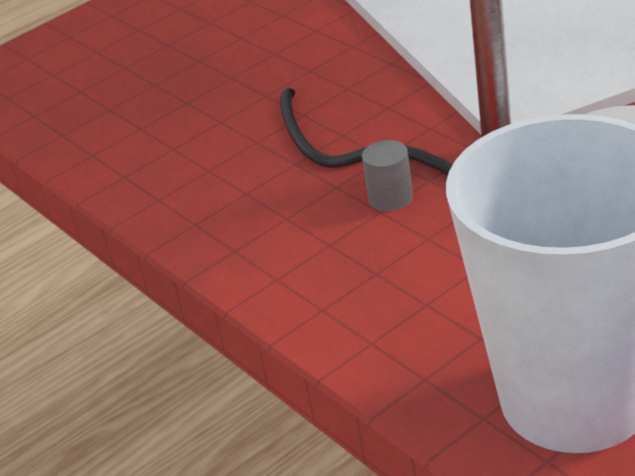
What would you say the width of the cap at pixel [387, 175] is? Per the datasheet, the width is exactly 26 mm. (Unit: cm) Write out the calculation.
True size ≈ 2.6 cm (your figure)
So the width is 2.6 cm.
